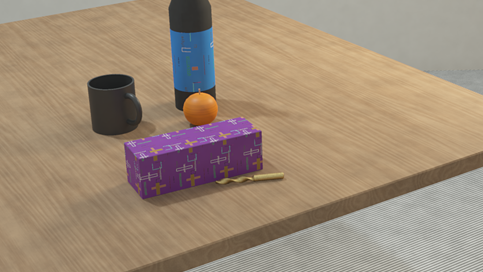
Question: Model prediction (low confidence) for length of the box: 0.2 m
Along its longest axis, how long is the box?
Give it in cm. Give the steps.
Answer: Distance ≈ 128.6 cm
Opposite edges: (127, 172), (262, 142)
Apparent size = √((262 - 127)² + (172 - 142)²) = 138 px
Focal length ≈ 850 px
Physical size = distance × apparent size / focal length = 128.6 × 138 / 850 = 20.9 cm
